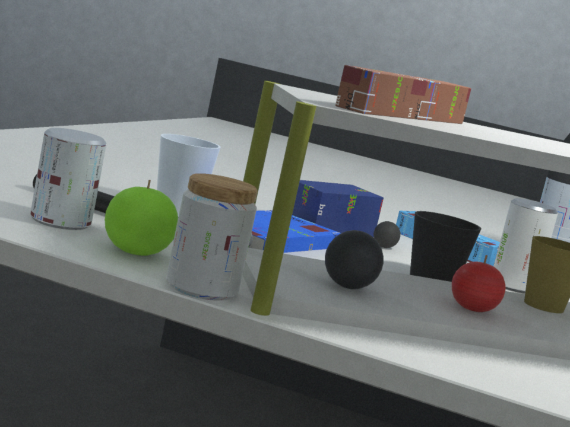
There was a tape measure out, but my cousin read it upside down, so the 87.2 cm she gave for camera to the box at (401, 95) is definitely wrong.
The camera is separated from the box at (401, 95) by 109.5 cm.
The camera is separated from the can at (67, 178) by 120.1 cm.
